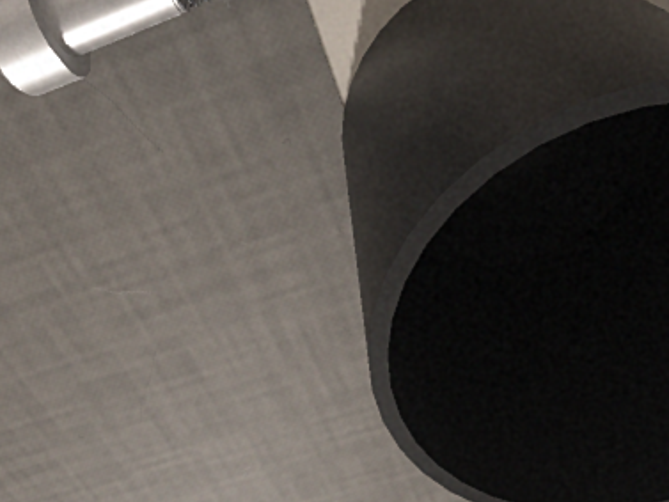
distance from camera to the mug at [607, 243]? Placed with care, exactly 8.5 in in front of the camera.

8.5 in

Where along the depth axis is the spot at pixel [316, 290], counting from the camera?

9.4 in

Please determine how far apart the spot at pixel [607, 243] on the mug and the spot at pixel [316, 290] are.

3.5 in

